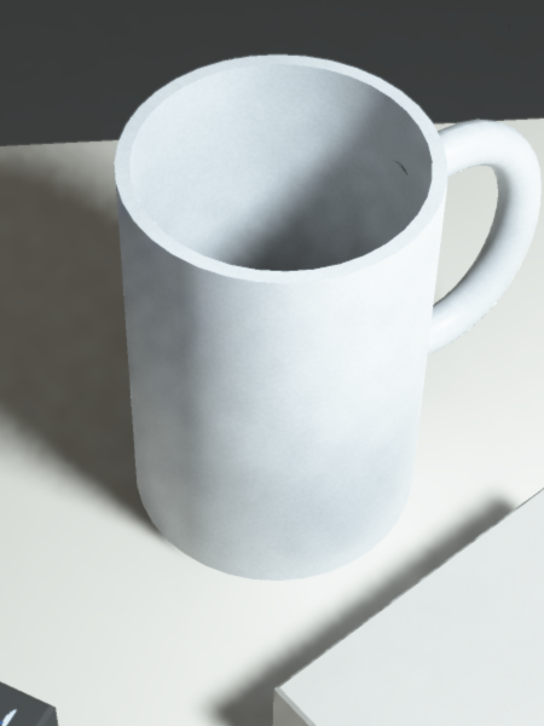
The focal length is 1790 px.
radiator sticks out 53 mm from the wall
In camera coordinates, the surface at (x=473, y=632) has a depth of 369 mm.
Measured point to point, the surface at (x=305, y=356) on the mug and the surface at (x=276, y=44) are 1219 mm apart.
